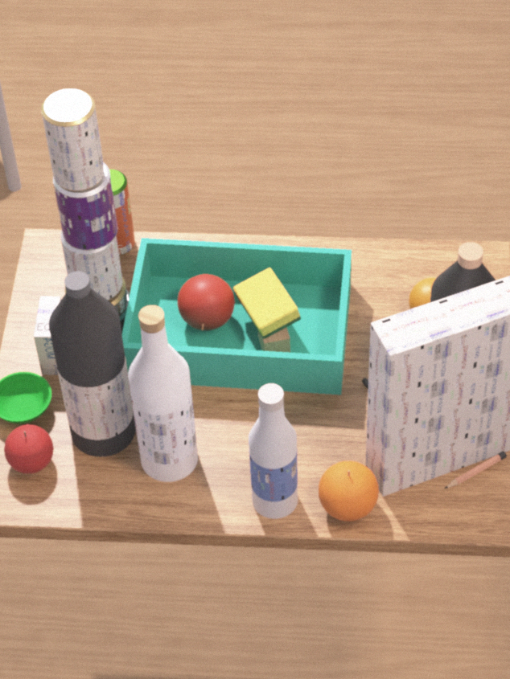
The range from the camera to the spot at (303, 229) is 11.2ft.
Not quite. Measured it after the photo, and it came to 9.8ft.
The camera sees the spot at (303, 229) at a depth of 9.8ft.
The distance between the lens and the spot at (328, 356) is 6.3ft.
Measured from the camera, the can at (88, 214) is 6.1ft away.
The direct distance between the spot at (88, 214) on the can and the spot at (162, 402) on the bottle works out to 0.8ft.
